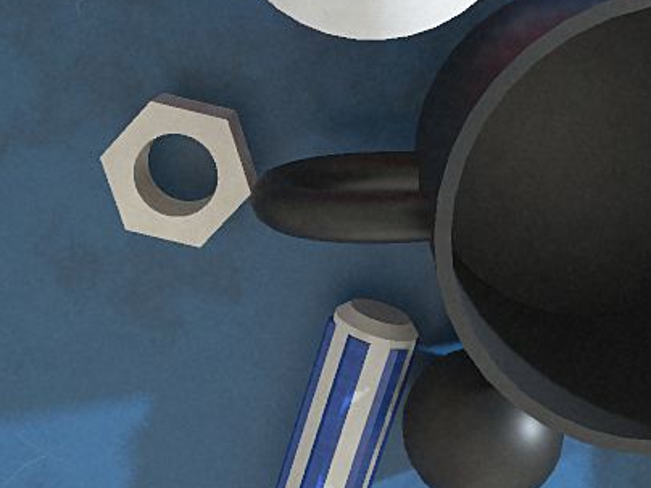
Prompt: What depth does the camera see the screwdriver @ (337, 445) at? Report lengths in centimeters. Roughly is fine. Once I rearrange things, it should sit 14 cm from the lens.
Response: 25 cm.

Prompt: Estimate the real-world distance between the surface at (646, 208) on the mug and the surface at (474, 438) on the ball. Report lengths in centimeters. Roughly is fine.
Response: 7 cm.

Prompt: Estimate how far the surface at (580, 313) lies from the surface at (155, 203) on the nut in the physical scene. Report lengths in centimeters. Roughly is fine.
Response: 11 cm.

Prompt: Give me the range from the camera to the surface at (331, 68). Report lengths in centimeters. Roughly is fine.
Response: 25 cm.

